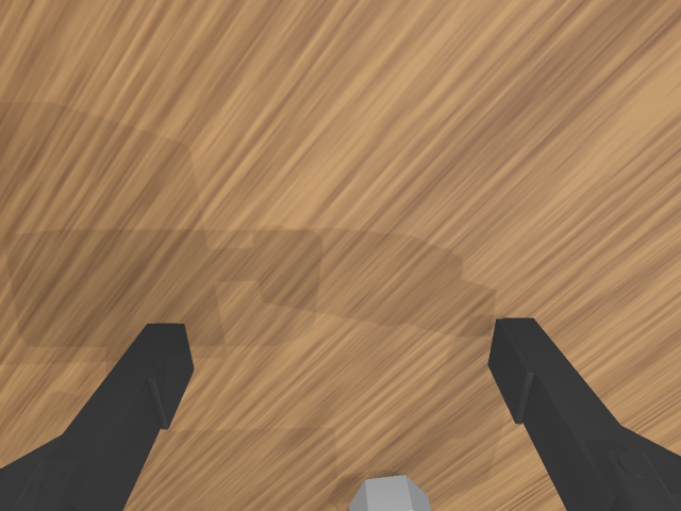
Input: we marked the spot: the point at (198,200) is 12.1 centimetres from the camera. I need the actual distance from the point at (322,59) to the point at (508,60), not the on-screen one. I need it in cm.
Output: 4.8 centimeters
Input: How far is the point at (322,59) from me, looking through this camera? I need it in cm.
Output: 10.7 centimeters
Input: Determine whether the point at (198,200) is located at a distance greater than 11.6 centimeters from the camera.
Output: yes
